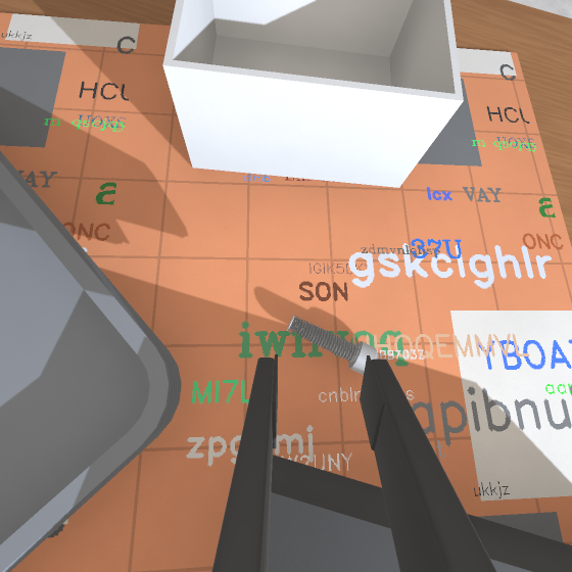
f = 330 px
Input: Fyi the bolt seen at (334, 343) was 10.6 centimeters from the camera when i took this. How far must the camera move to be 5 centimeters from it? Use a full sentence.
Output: It works out to 5.6 centimeters.
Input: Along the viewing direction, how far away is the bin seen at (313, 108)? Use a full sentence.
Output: Relative to the camera, the bin seen at (313, 108) sits at a depth of 9.8 centimeters.
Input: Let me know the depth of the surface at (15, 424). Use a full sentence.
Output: Along the camera's viewing axis, the surface at (15, 424) is 9.6 centimeters out.
